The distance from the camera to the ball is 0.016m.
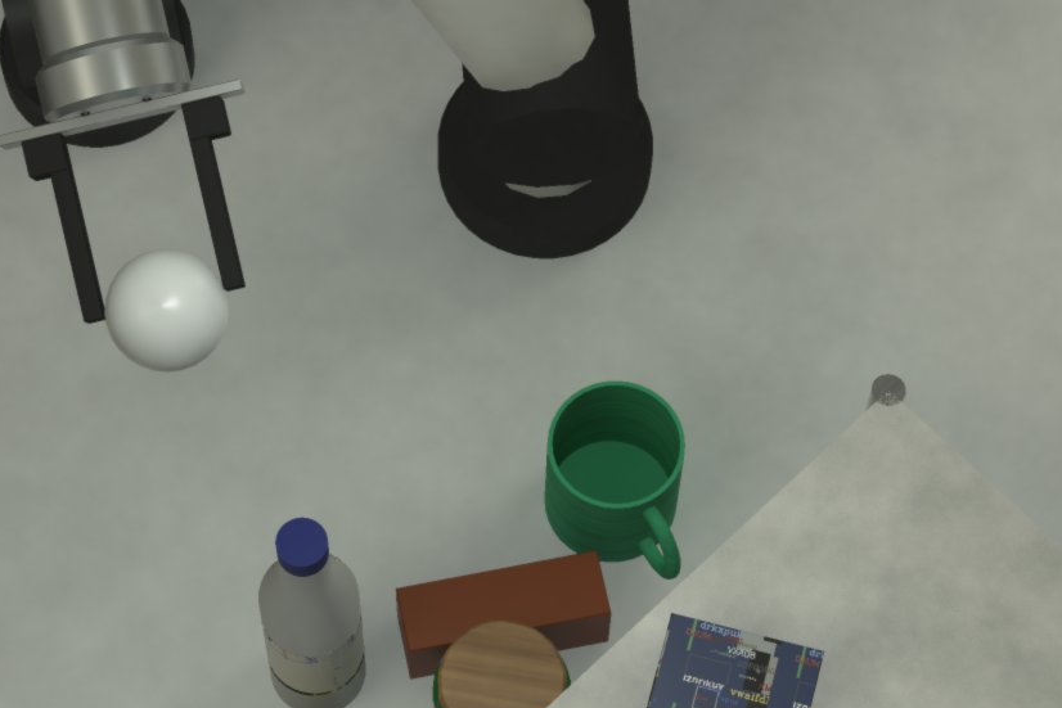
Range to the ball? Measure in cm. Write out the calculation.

0.016m can't be right, so I'll go by the picture.
Physical span ~ 6.5 cm
Opposite edges: (123, 353), (210, 267)
Apparent span = sqrt((210 - 123)**2 + (353 - 267)**2) = 122 px
Focal length ~ 3510 px
Distance from the camera = focal length * physical span / apparent span = 3510 * 6.5 / 122 = 187.0 cm
